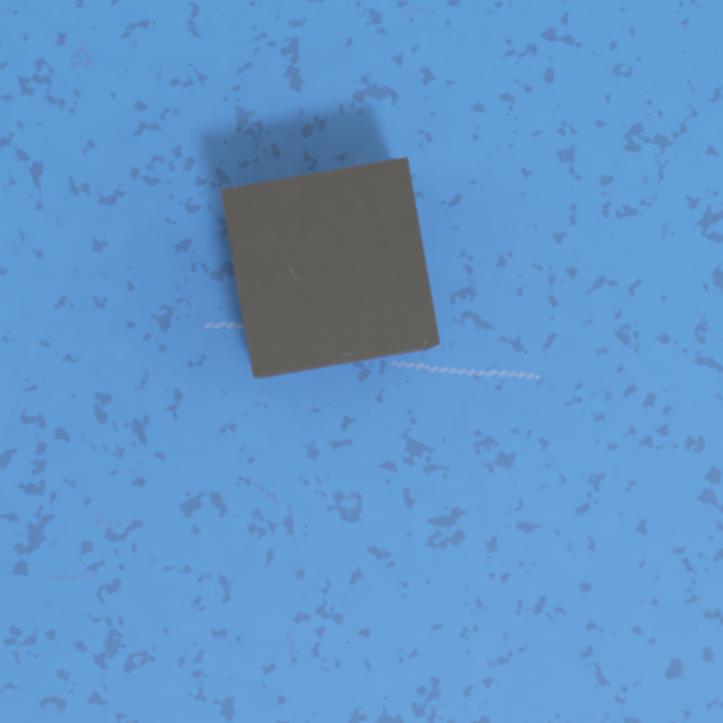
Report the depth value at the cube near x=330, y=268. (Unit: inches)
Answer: It's roughly 12.2 in from the lens.
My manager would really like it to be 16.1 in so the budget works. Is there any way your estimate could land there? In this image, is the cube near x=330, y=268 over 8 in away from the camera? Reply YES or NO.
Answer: YES
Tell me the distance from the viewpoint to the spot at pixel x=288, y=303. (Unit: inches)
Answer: It's roughly 12.2 in from the lens.
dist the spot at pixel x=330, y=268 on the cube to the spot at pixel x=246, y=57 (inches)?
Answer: My estimate is 1.9 in.
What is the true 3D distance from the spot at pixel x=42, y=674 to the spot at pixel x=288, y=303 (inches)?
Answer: approx 3 in
